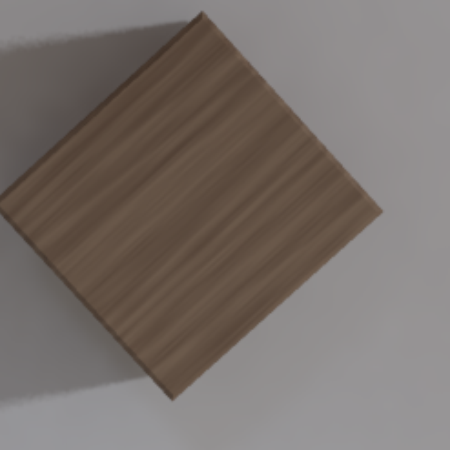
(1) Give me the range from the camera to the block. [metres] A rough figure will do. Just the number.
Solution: 0.21
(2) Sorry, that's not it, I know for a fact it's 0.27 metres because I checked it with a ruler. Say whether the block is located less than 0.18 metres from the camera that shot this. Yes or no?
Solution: no
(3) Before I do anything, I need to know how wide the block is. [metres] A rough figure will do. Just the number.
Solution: 0.06
